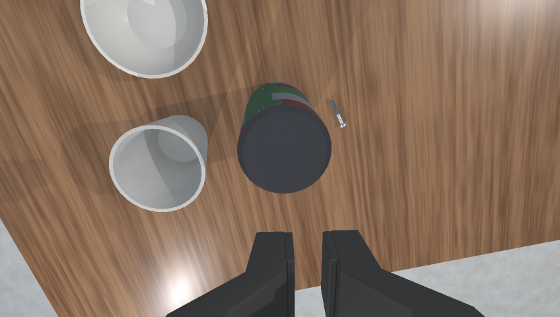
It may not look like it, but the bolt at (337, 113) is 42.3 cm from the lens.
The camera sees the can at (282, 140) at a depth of 27.7 cm.
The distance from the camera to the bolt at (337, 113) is 42.3 cm.
